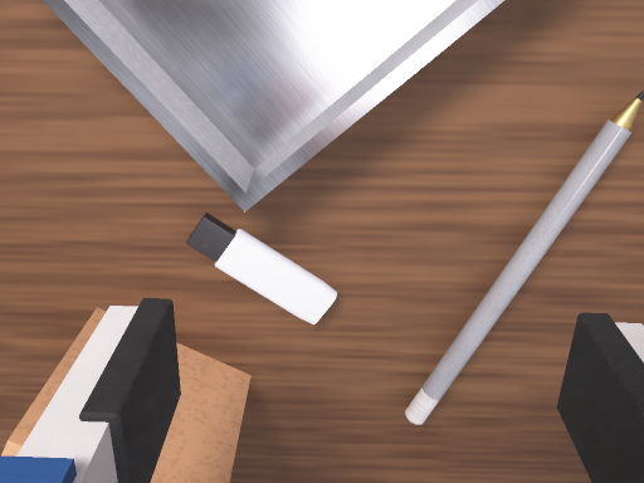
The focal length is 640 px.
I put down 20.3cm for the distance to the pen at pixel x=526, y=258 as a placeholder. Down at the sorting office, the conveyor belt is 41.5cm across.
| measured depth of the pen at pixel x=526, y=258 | 21cm |
